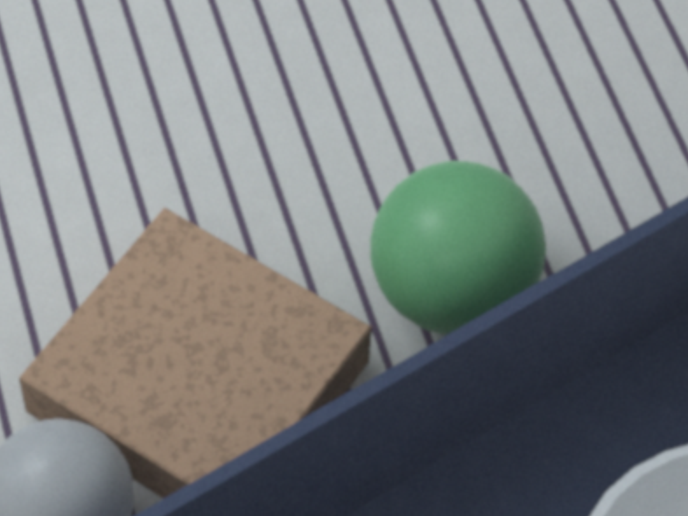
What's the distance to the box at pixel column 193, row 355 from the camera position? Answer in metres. 0.665m
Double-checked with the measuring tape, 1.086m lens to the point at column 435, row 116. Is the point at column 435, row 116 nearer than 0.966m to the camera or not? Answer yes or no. no
